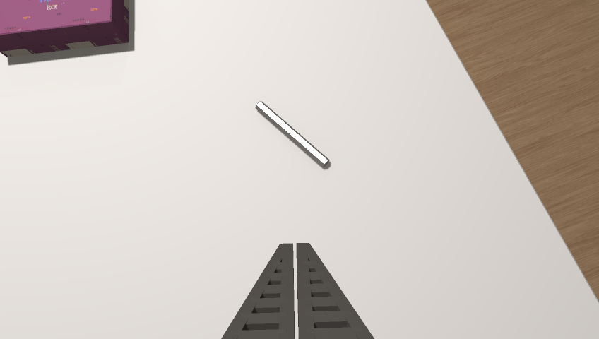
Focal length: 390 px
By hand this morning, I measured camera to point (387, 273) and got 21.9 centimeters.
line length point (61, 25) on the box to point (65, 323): 17.7 centimeters
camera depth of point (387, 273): 21.9 centimeters
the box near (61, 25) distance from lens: 24.2 centimeters
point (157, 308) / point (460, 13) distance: 85.1 centimeters
